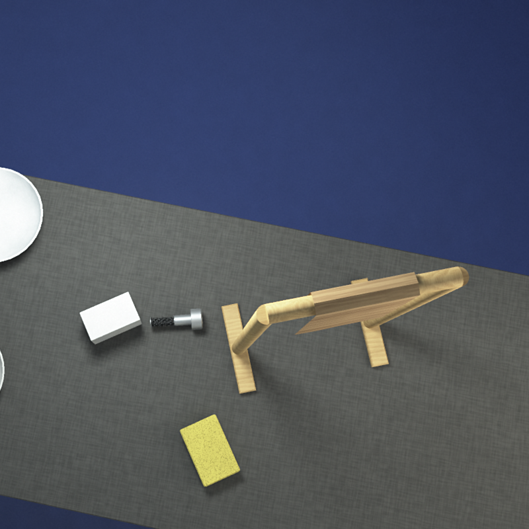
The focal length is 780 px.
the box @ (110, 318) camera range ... 1.36 m
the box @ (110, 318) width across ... 0.06 m
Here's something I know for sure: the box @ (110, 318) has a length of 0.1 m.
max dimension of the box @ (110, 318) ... 0.1 m
